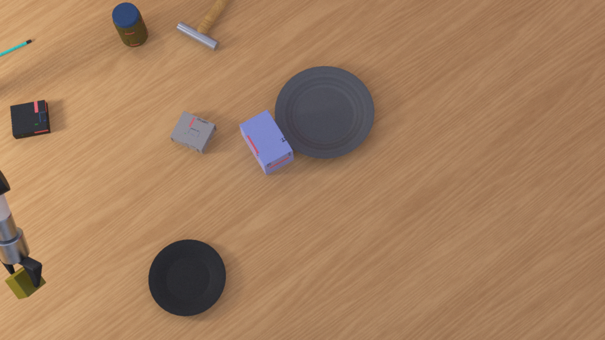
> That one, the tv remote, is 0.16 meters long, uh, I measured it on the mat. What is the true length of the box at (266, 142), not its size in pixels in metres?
0.13 meters.
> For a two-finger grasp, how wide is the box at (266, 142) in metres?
0.08 meters.
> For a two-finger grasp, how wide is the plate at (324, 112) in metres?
0.23 meters.
